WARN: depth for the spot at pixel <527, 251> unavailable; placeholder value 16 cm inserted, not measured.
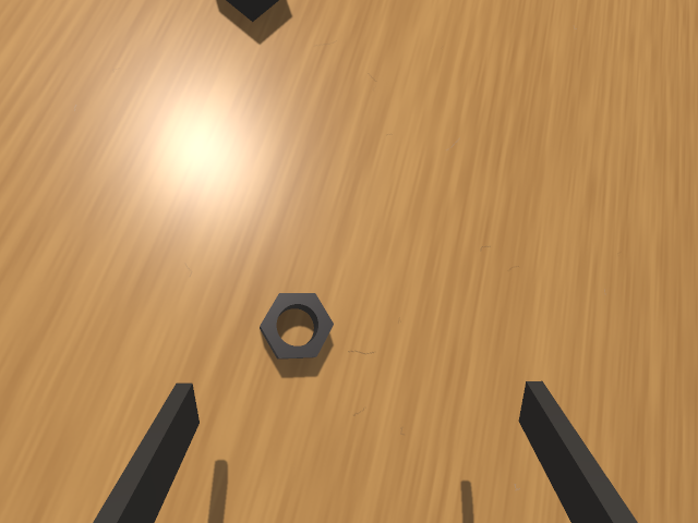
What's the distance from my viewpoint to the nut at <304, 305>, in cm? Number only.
12.7
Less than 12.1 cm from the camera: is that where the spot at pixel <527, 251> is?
No.
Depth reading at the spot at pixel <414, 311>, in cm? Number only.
14.5
